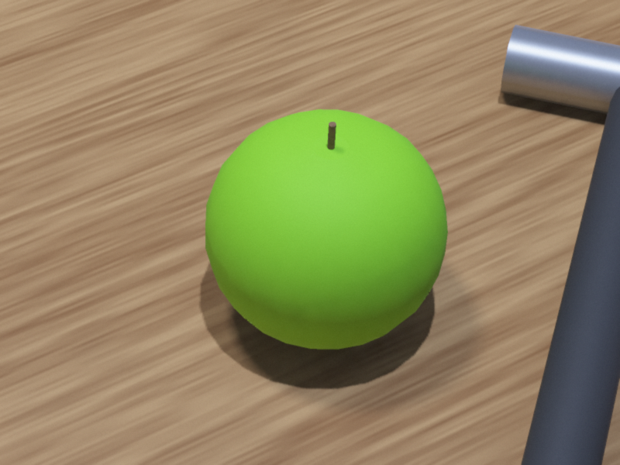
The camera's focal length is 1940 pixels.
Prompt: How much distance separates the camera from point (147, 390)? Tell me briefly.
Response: 25.8 inches.

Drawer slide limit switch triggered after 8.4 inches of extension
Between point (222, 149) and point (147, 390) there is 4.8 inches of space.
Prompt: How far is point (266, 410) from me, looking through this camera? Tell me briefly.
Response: 25.8 inches from the camera.

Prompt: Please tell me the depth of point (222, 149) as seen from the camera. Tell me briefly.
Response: 29.3 inches.

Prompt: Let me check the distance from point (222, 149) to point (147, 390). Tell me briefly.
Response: It comes to 4.8 inches.

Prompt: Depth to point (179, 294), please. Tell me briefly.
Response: The depth is 27.2 inches.

